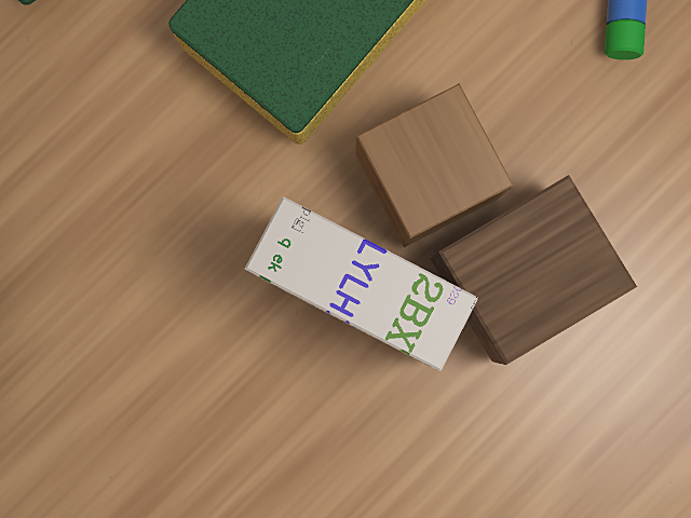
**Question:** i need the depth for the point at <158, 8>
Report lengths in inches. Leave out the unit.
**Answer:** 17.2

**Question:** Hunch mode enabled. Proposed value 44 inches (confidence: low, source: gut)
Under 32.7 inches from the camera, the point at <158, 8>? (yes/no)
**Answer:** yes

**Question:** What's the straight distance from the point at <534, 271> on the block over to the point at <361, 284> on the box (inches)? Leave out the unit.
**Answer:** 3.2

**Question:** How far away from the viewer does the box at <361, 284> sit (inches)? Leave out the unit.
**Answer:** 13.5

